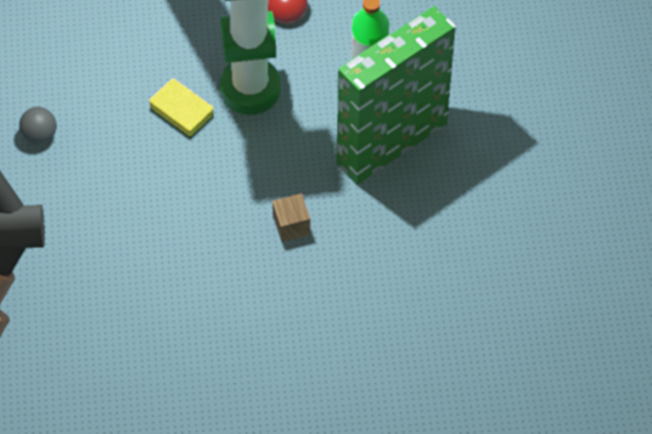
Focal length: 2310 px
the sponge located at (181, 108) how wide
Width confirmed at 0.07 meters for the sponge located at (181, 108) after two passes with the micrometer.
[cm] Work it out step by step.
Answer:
Real size = 7.0 cm (as stated)
No estimate is needed, so the answer is 7.0 cm.
